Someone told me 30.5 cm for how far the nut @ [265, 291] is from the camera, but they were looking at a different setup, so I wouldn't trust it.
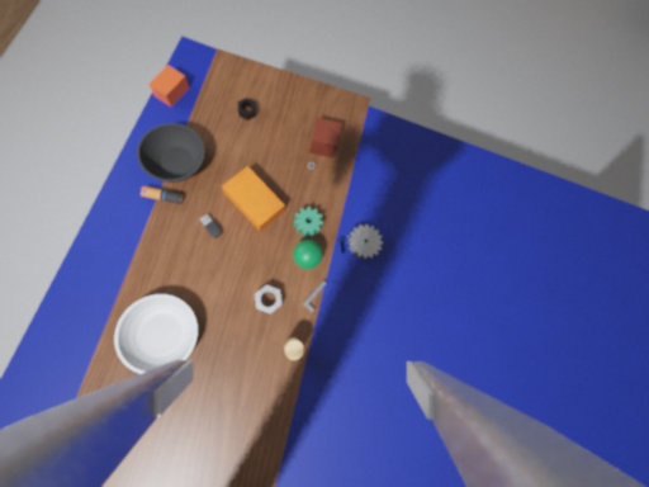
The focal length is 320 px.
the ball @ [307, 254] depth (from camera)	40.9 cm
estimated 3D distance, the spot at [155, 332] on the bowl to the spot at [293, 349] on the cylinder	17.4 cm
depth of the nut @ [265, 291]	41.4 cm
